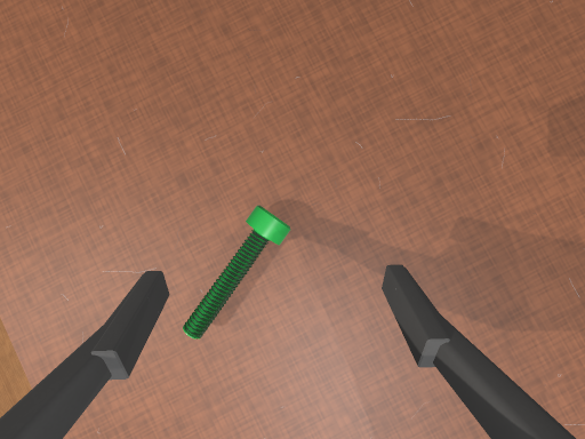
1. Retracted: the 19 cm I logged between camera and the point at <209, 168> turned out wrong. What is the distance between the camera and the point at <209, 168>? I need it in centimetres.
about 21 cm
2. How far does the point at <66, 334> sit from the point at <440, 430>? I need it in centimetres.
about 30 cm
